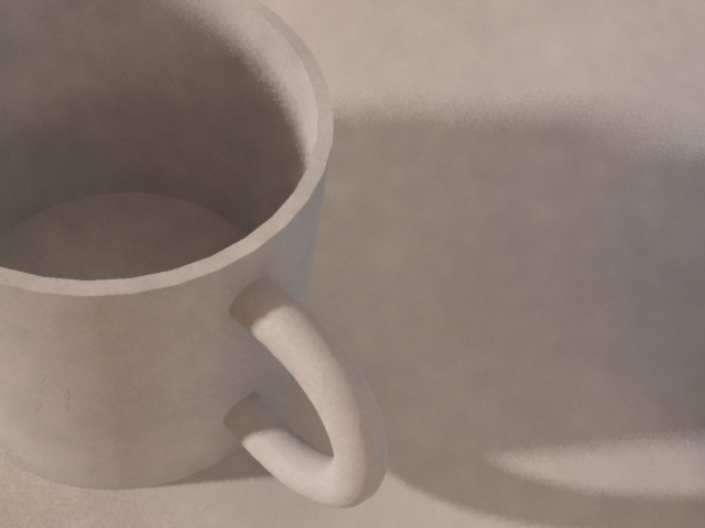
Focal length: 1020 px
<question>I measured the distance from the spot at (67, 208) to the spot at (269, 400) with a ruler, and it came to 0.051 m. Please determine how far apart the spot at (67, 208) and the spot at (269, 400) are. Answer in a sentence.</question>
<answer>As the crow flies, the spot at (67, 208) to the spot at (269, 400) is 0.051 m.</answer>
